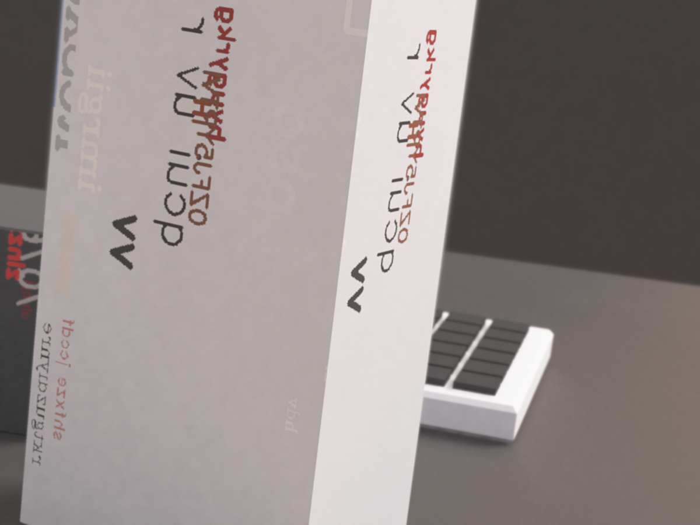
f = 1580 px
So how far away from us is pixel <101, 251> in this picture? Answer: 41cm.
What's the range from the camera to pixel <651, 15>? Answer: 112cm.
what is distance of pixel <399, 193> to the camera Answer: 40cm.
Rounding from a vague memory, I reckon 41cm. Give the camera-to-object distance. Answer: 40cm.
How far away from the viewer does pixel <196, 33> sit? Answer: 39cm.
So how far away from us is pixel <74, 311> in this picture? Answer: 42cm.
